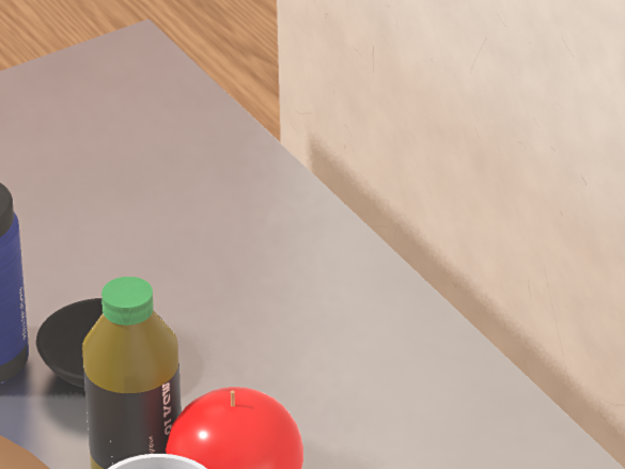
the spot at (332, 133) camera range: 2.83 m
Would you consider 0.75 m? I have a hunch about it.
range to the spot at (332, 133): 2.83 m
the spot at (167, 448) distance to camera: 2.32 m
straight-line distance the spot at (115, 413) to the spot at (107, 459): 0.04 m
